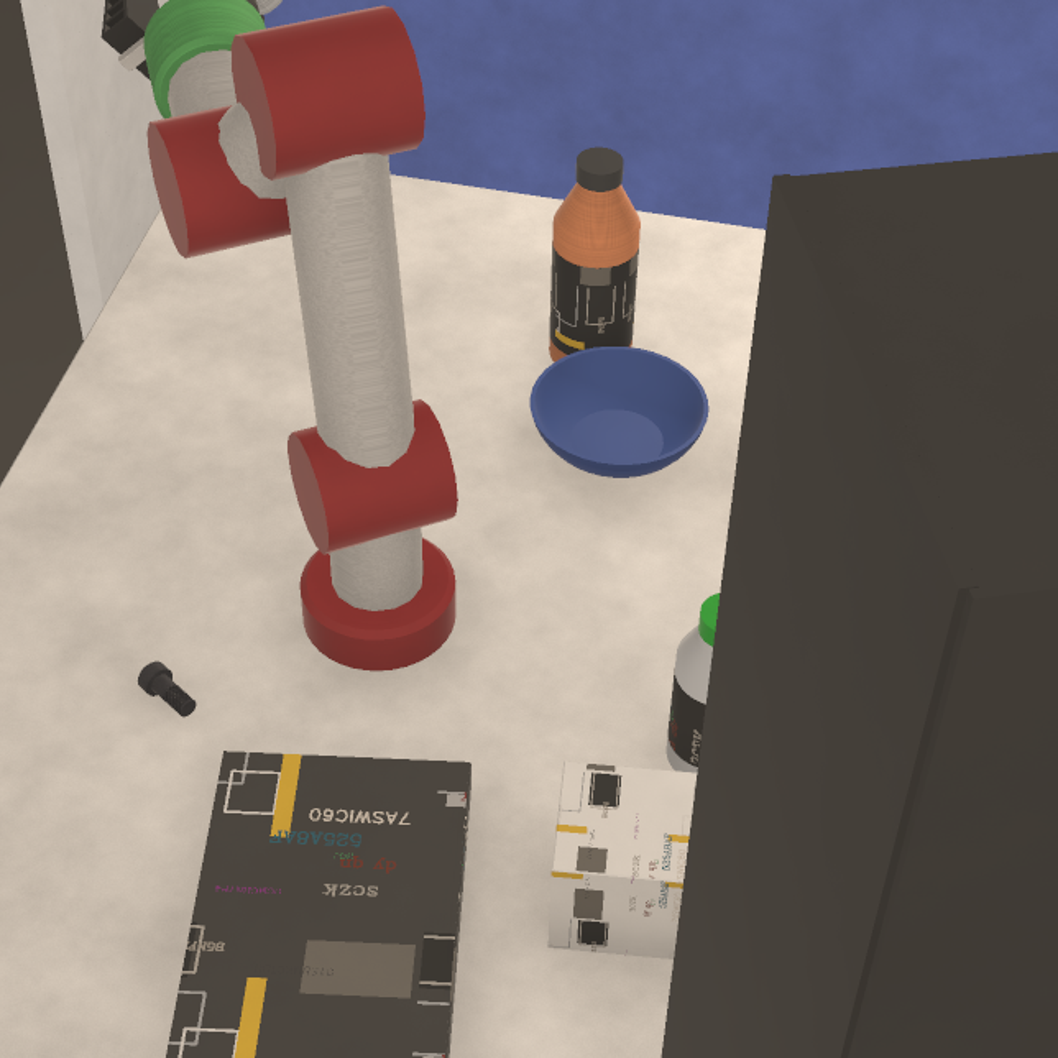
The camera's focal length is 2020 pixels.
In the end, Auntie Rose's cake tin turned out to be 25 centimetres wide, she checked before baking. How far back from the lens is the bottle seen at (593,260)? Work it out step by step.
Actual size ≈ 13.4 cm
Edge pixels: (592, 347), (599, 148)
Apparent size = √((599 - 592)² + (347 - 148)²) = 199 px
Depth = focal length · actual size / apparent size = 2020 · 13.4 / 199 = 136.0 cm
